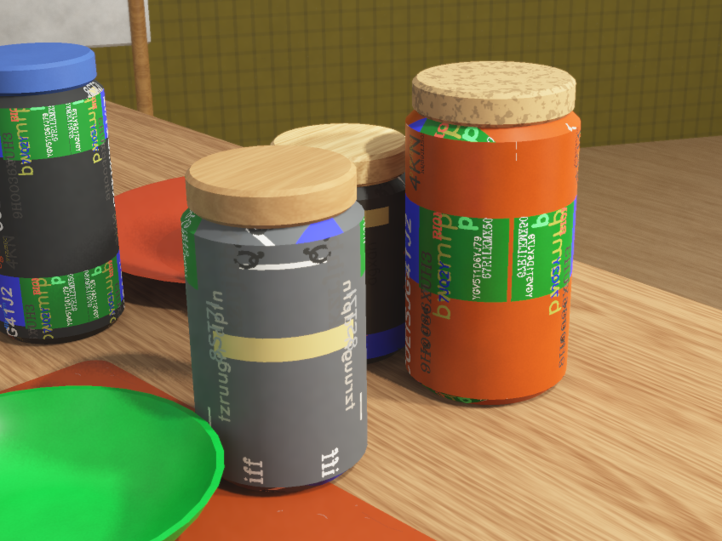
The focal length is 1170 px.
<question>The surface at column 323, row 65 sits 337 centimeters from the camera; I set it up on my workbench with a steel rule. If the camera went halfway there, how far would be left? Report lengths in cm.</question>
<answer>168.5 centimeters.</answer>
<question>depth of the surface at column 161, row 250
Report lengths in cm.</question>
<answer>69.3 centimeters.</answer>
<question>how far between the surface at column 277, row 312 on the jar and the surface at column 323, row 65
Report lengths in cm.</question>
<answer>301.7 centimeters.</answer>
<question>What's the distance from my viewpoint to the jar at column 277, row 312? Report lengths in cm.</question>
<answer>41.5 centimeters.</answer>
